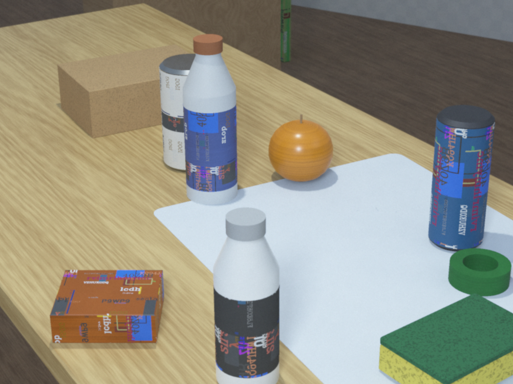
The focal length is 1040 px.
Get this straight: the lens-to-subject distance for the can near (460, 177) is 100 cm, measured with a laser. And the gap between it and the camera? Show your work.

Distance from the camera: about 100.0 cm (your figure)
So the depth is 100.0 cm.
